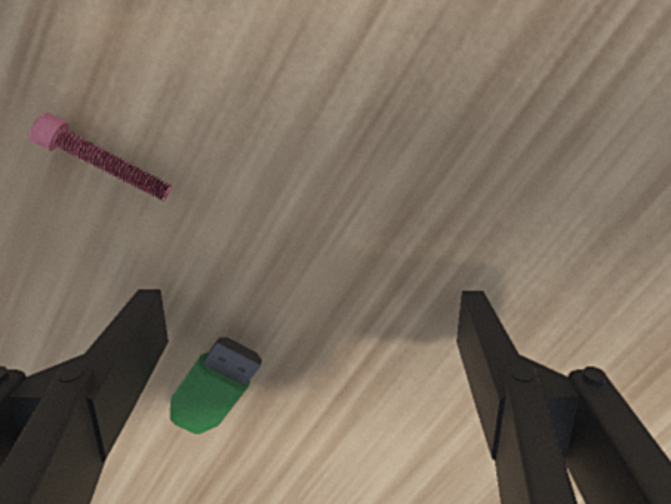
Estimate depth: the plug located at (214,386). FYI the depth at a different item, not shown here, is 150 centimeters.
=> 15.5 centimeters
